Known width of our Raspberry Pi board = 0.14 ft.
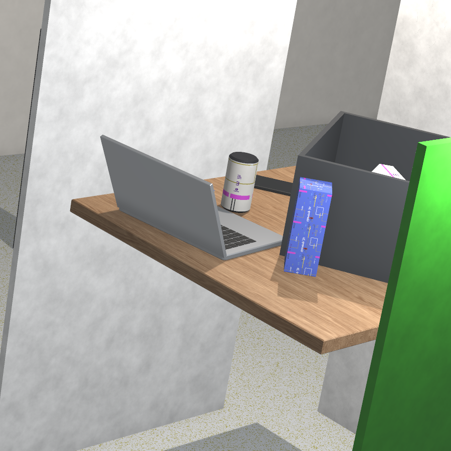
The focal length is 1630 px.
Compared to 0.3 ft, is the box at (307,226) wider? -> Nope.
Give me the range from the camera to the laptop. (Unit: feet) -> 10.8
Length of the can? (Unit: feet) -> 0.4
